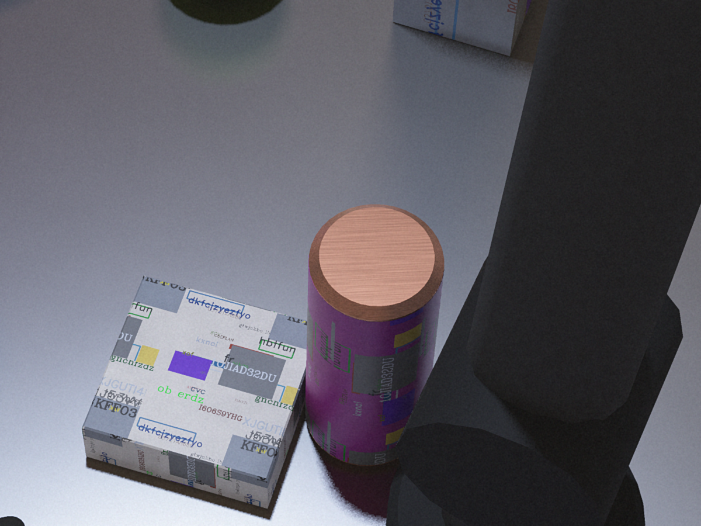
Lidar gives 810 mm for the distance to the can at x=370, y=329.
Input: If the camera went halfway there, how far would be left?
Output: 405 mm
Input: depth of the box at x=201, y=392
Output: about 889 mm
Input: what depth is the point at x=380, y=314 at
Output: about 804 mm
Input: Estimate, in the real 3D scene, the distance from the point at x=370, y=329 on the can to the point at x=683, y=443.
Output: about 163 mm
